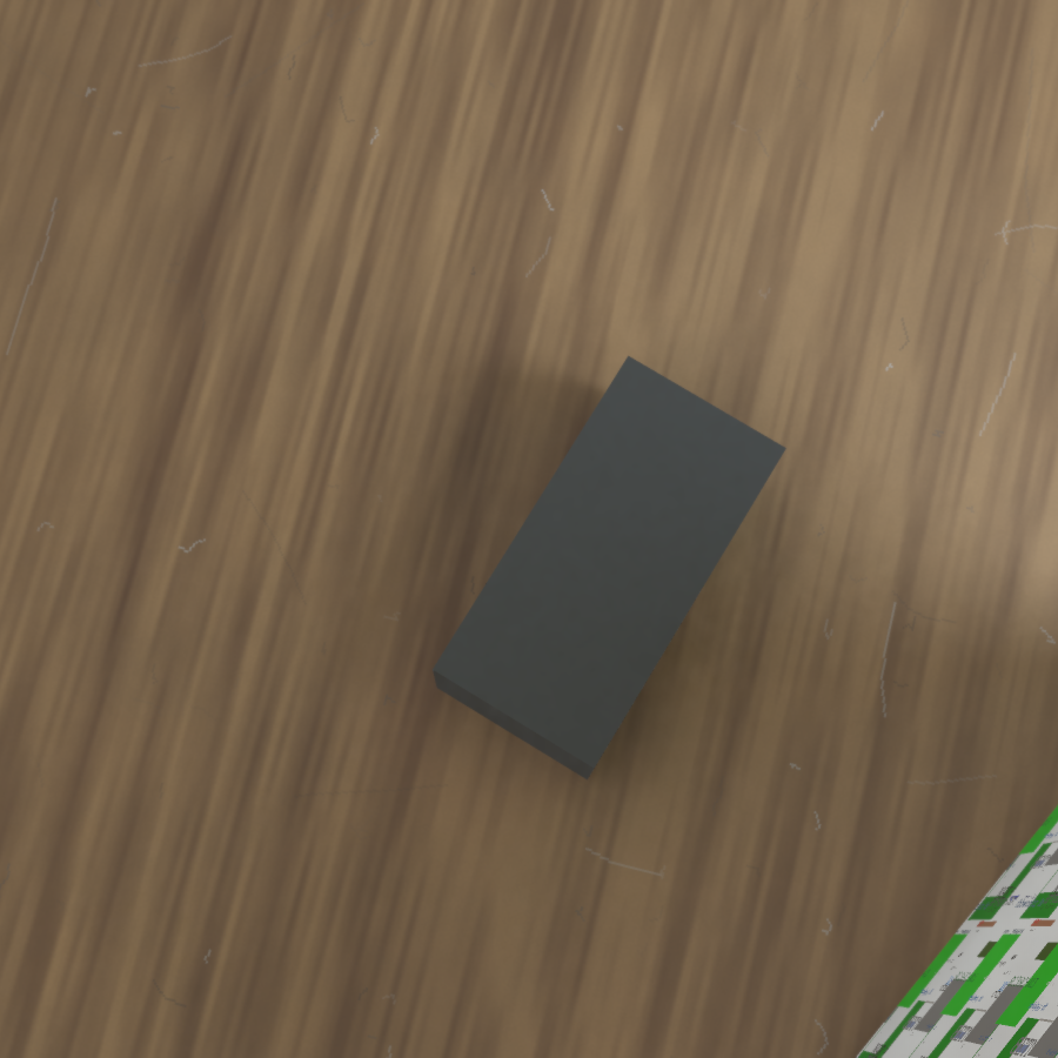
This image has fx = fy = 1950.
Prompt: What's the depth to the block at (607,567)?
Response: 51.2 centimeters.

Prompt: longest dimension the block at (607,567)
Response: 10.1 centimeters.

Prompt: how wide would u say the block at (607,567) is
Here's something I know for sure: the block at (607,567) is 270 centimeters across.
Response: 270 centimeters can't be right. It looks like about 4.8 centimeters.

